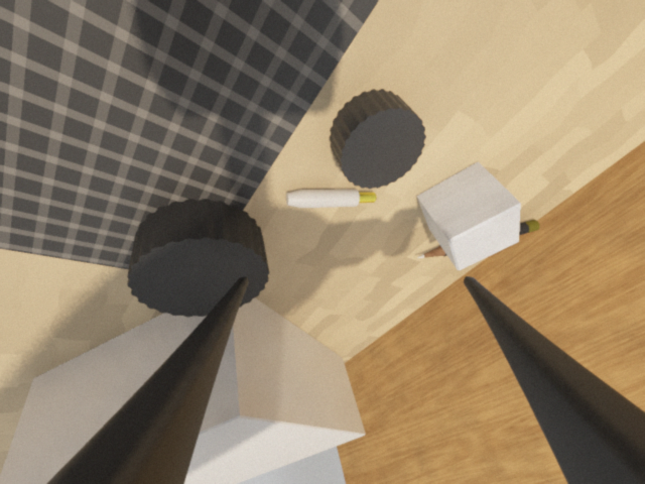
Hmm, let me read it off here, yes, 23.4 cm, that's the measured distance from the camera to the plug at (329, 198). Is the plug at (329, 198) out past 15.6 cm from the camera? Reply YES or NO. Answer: YES
